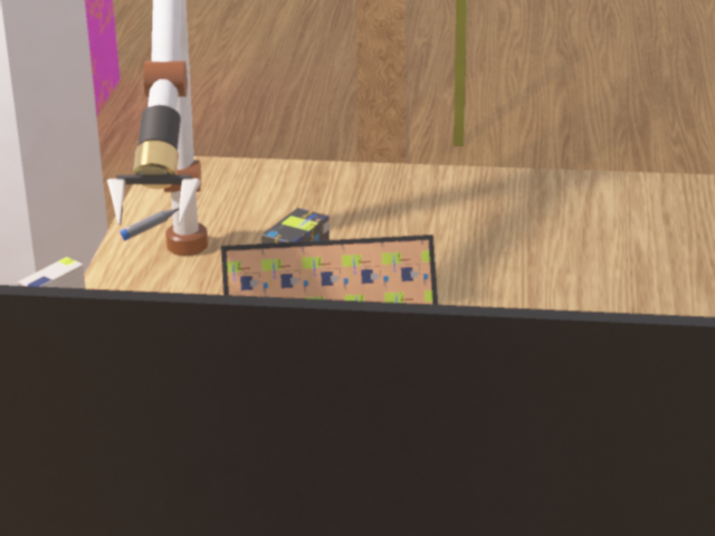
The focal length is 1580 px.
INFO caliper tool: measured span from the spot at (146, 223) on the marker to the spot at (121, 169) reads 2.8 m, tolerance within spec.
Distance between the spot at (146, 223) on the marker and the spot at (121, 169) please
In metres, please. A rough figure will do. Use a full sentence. As the crow flies, the spot at (146, 223) on the marker to the spot at (121, 169) is 2.8 m.
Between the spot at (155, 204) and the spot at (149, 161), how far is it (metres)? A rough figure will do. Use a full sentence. A string stretched from the spot at (149, 161) to the spot at (155, 204) would measure 0.6 m.
